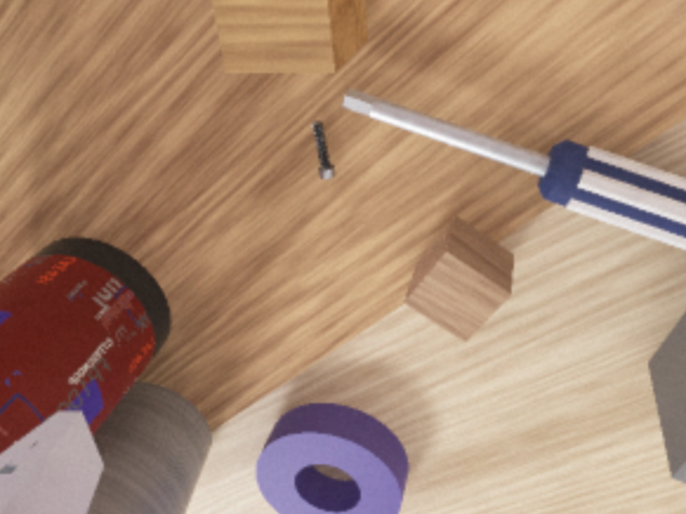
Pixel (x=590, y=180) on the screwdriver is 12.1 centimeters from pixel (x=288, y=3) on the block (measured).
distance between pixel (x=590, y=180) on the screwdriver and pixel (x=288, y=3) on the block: 12.1 centimeters.
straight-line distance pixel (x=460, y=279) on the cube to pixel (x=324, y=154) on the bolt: 7.7 centimeters.
